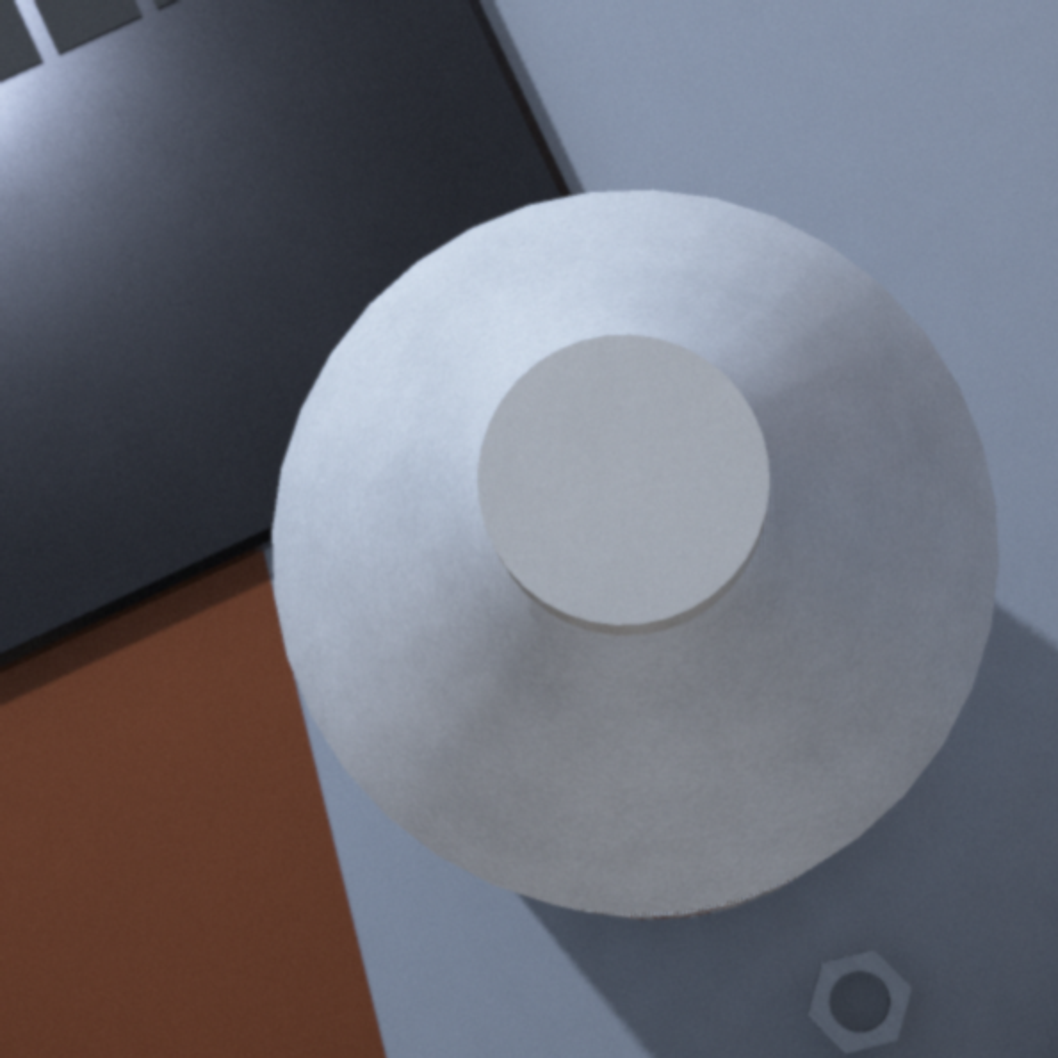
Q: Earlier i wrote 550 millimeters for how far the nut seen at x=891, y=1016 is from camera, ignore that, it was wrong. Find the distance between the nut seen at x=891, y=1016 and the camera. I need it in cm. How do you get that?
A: Real size ≈ 1.8 cm
Opposite edges: (821, 963), (897, 1038)
Size in pixels = √((897 − 821)² + (1038 − 963)²) = 107 px
Focal length ≈ 4220 px
Distance = focal length × real size / size in pixels = 4220 × 1.8 / 107 = 71.0 cm
